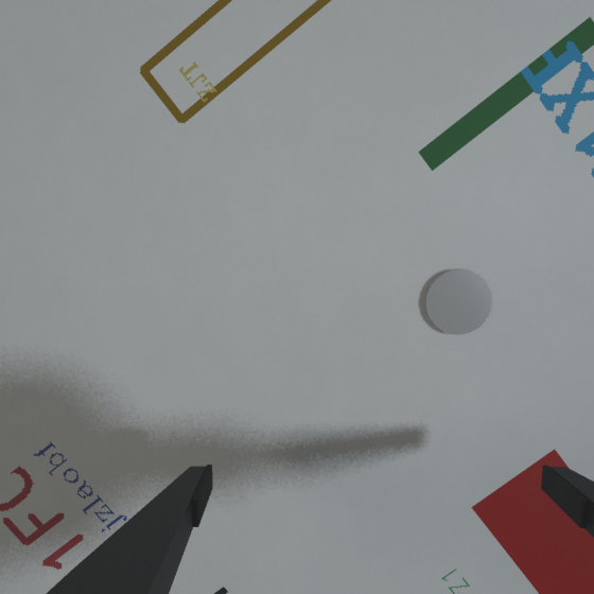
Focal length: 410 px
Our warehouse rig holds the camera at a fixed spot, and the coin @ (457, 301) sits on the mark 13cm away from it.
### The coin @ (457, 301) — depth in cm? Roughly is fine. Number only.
13

